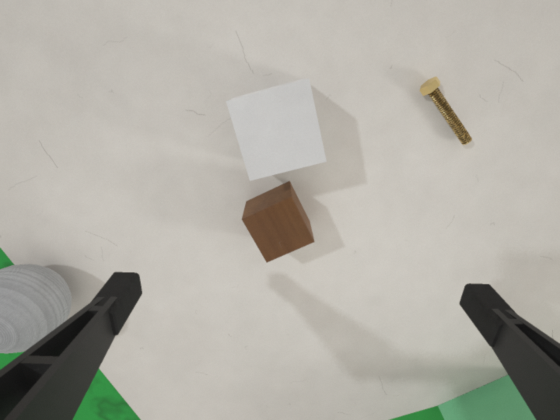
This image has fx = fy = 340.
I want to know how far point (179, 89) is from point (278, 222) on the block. 2.9 inches
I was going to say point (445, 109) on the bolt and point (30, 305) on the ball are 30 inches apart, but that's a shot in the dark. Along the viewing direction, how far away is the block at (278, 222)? 5.9 inches
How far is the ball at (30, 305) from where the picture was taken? 6.1 inches
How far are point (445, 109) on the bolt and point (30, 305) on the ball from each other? 8.2 inches
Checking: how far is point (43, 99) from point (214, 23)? 3.4 inches
